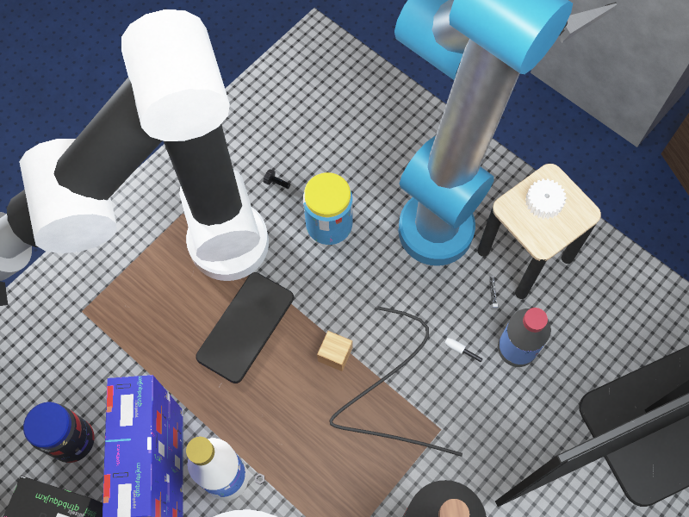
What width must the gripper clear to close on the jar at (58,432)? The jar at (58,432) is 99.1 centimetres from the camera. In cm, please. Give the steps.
Distance from the camera = 99.1 cm (given)
Endpoints: (47, 454), (69, 410)
Apparent size = sqrt((69 - 47)^2 + (454 - 410)^2) = 49 px
Focal length ≈ 860 px
Real size = distance from the camera * apparent size / focal length = 99.1 * 49 / 860 = 5.6 cm
